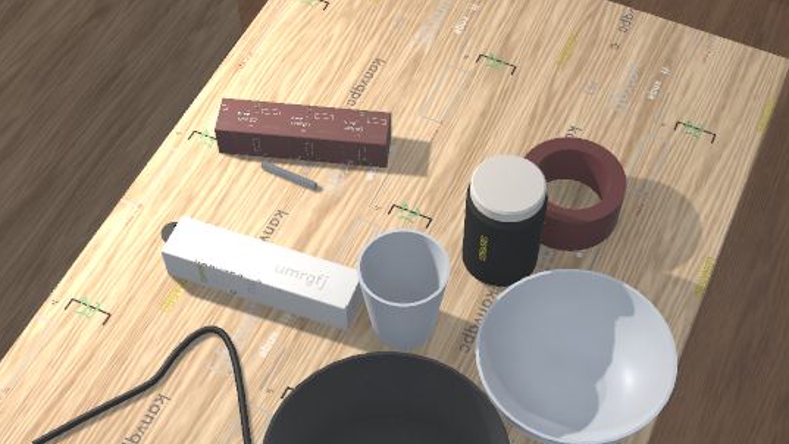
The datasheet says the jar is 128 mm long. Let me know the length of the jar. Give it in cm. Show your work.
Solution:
Real size ≈ 12.8 cm (as stated)
So the length is 12.8 cm.
